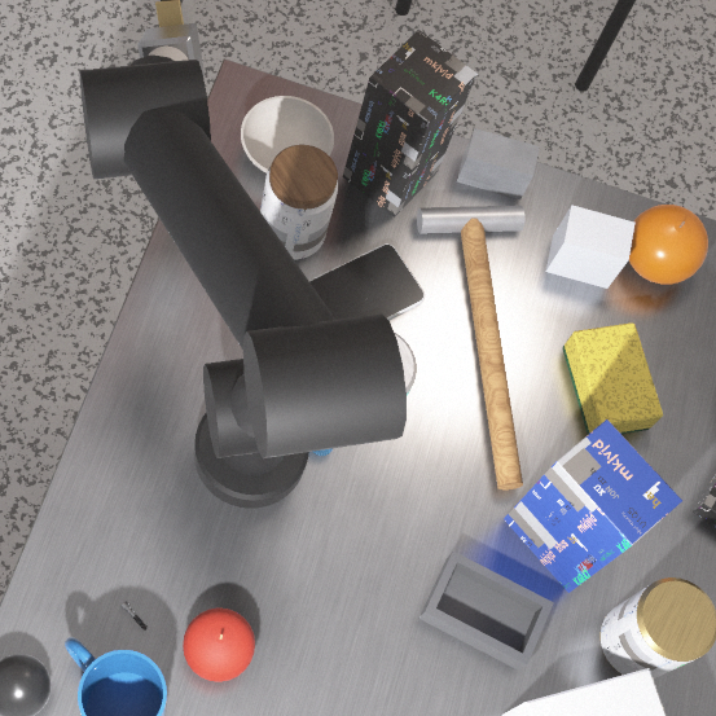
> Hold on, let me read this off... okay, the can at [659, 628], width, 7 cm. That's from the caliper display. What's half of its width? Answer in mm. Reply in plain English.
Going by the figure you gave, it's 35 mm.
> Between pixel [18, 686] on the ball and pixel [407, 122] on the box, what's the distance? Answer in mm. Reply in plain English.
I get 619 mm.
